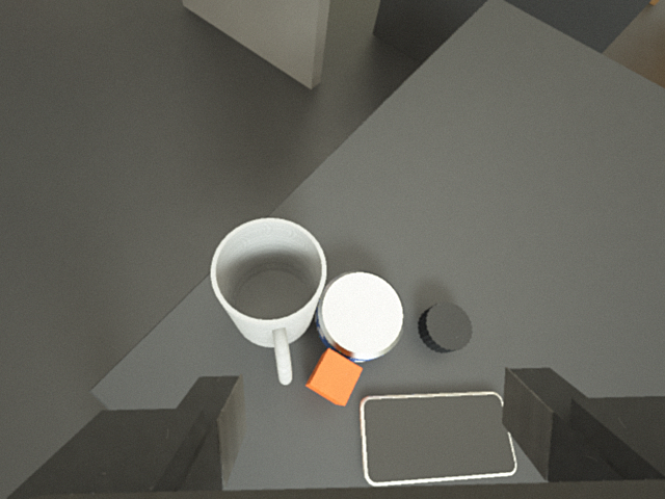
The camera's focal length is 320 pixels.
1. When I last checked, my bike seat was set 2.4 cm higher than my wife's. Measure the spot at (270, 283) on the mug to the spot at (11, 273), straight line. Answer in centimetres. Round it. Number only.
99
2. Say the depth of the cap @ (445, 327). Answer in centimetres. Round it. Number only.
32
